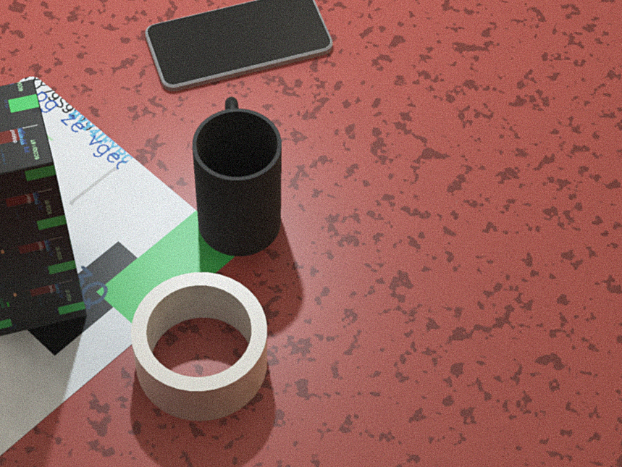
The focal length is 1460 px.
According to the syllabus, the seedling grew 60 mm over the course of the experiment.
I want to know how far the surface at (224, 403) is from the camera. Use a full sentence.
The range from the camera to the surface at (224, 403) is 1049 mm.
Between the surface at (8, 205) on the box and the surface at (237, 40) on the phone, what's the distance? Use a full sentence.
The segment joining the surface at (8, 205) on the box and the surface at (237, 40) on the phone has a length of 350 mm.
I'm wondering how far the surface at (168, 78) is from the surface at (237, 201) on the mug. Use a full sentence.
In the real scene, the surface at (237, 201) on the mug and the surface at (168, 78) are separated by 195 mm, point to point.
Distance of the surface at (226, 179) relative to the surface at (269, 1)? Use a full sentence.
The 3D distance between the surface at (269, 1) and the surface at (226, 179) comes to 276 mm.
